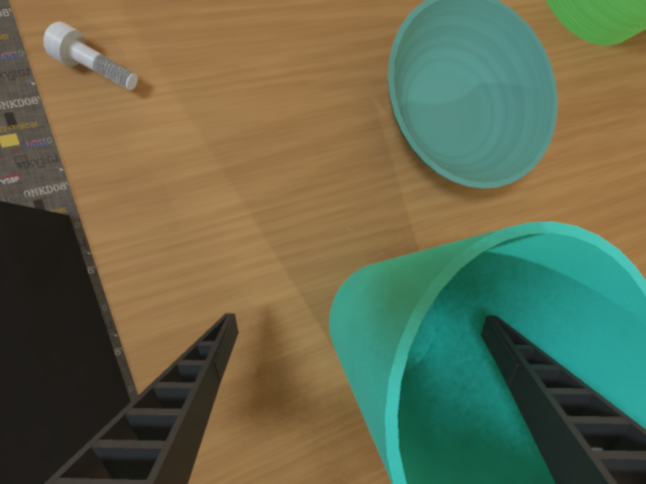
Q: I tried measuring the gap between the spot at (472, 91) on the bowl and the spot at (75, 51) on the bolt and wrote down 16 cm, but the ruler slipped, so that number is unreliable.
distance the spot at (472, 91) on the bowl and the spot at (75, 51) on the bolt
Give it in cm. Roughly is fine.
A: 20
